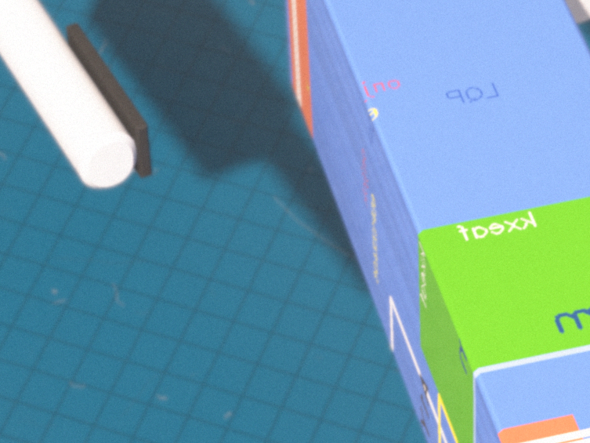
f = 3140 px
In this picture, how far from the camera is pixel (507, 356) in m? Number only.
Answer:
0.477
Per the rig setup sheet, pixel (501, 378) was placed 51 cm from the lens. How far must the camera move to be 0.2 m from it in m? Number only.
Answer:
0.31
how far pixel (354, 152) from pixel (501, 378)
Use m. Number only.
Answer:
0.086
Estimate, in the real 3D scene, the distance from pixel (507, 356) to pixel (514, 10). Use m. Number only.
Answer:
0.089
